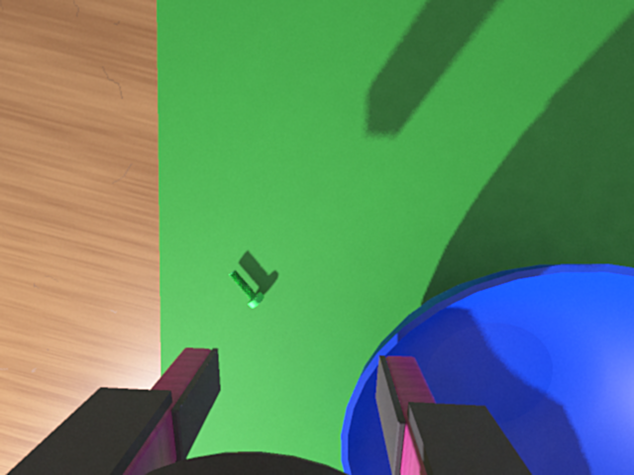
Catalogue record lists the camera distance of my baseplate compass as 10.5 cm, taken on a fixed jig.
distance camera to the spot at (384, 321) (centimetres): 16.4
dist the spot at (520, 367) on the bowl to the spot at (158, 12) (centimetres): 26.7
